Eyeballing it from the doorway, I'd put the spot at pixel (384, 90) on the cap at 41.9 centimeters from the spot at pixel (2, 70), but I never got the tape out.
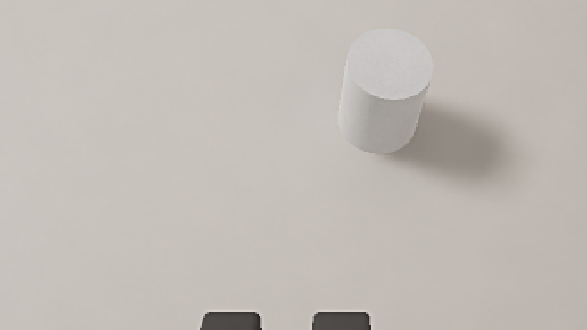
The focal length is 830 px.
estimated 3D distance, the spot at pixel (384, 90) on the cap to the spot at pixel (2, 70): 12.1 centimeters
